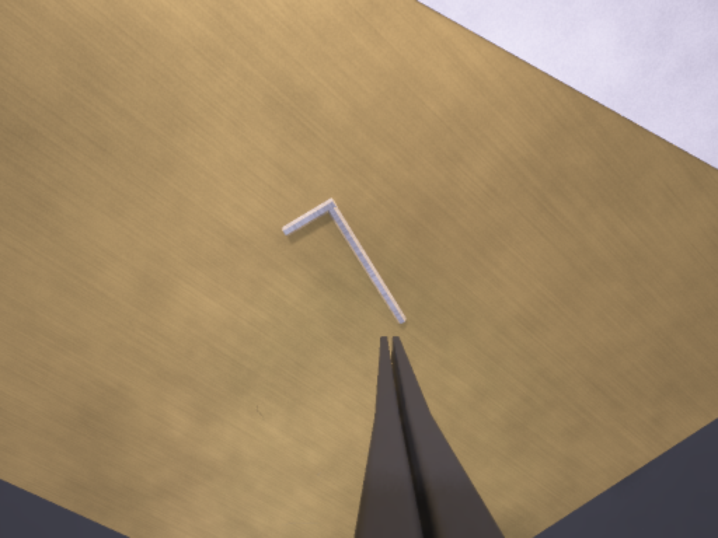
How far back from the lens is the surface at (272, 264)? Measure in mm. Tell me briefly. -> Depth: 170 millimetres.
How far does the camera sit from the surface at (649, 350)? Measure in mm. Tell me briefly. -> The depth is 189 millimetres.
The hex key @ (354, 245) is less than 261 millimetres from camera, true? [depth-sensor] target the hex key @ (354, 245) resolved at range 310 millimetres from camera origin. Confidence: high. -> no
